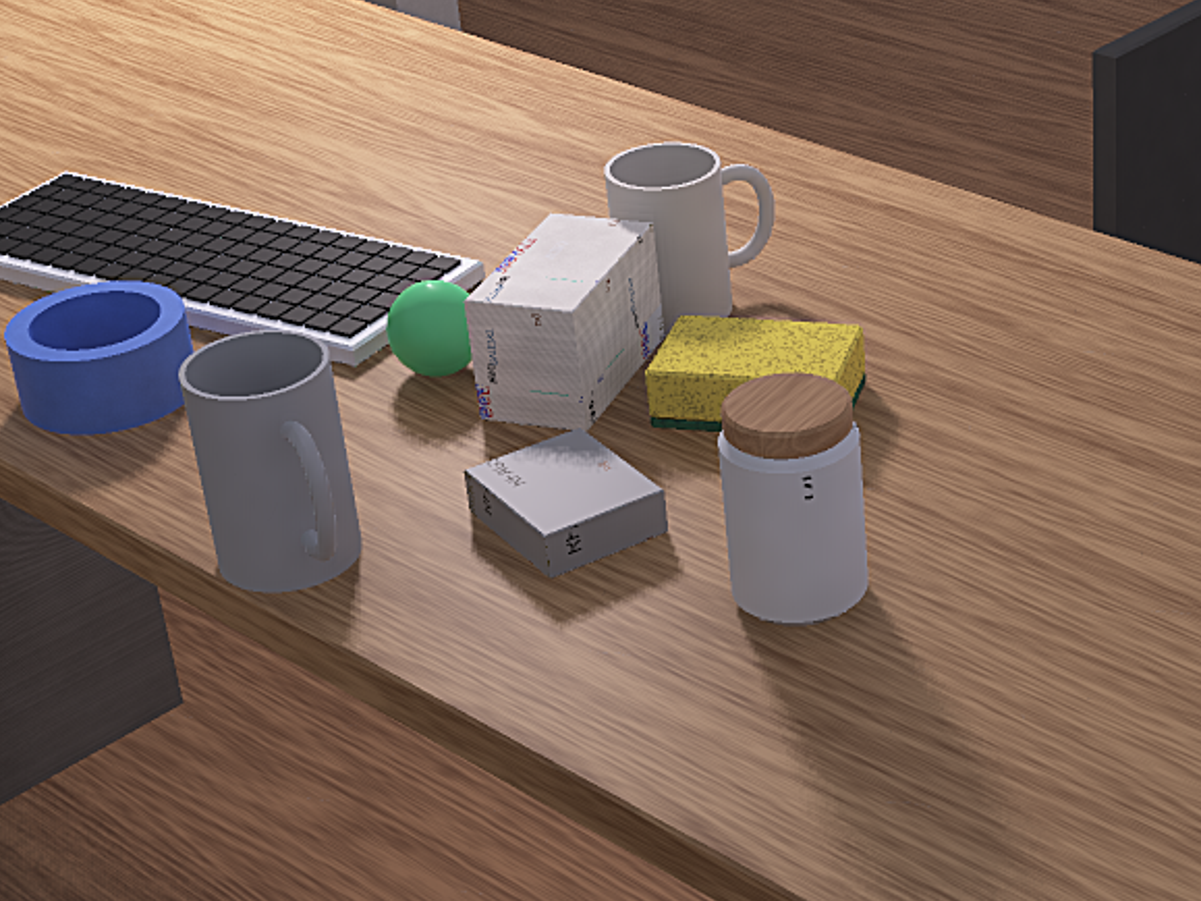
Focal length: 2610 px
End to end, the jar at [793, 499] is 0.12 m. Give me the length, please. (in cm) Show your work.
True span ~ 12.0 cm (from the question)
No estimate is needed, so the answer is 12.0 cm.
